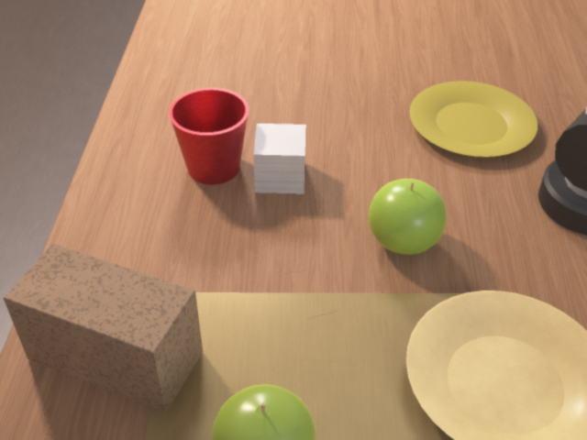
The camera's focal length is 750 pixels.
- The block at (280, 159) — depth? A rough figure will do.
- 83 centimeters.
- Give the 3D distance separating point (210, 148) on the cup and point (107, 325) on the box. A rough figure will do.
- 28 centimeters.
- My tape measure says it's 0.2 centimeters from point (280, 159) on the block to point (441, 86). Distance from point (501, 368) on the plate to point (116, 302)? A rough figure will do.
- 35 centimeters.
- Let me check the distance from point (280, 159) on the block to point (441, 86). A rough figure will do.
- About 30 centimeters, going by the photo. Is 0.2 centimeters a typo?
